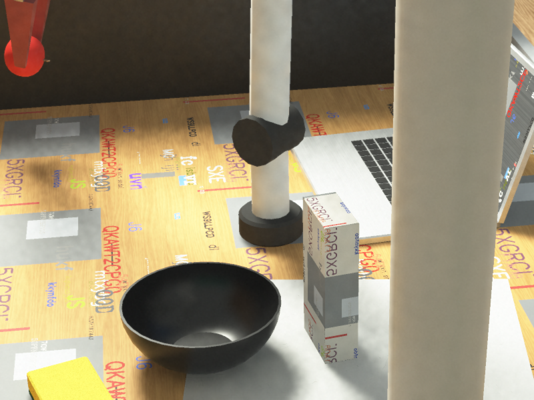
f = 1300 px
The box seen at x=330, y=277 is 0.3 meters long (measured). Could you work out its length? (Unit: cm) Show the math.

True size ~ 30.0 cm (given)
There's nothing to calculate: the length is 30.0 cm.
